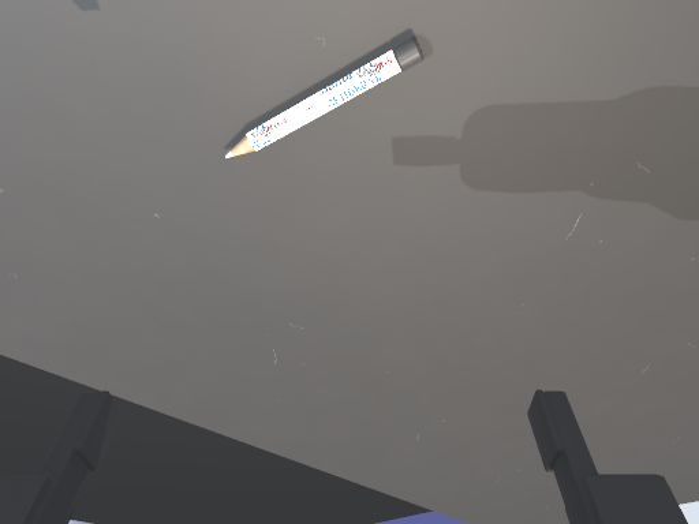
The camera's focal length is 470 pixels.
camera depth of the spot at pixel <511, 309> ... 36.4 cm.
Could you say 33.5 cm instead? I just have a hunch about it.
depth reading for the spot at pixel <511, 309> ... 36.4 cm.
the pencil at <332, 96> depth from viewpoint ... 20.8 cm.
